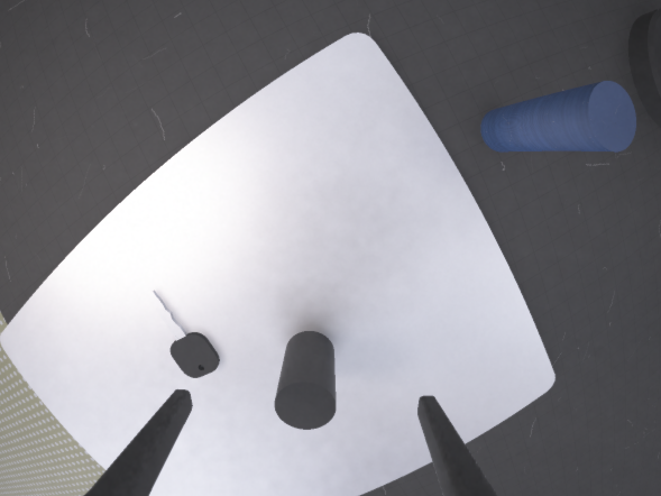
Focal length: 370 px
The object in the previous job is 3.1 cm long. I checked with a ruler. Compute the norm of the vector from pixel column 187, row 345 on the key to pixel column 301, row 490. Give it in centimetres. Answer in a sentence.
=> The Euclidean distance from pixel column 187, row 345 on the key to pixel column 301, row 490 measures 14 cm.
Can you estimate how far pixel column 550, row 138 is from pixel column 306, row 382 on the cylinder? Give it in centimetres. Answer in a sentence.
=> A straight line from pixel column 306, row 382 on the cylinder to pixel column 550, row 138 would be 13.9 cm long.
